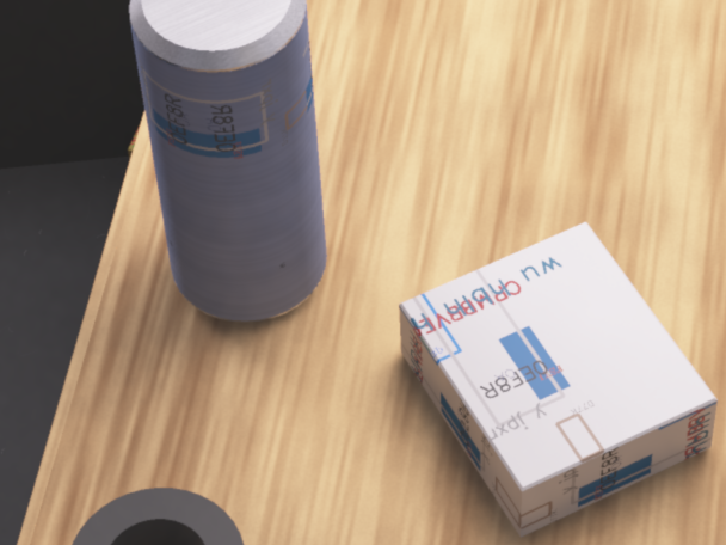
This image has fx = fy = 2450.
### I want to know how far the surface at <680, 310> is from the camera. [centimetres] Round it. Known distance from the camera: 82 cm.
82 cm

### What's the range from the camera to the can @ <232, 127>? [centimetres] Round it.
approximately 74 cm

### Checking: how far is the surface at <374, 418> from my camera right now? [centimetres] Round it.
approximately 80 cm

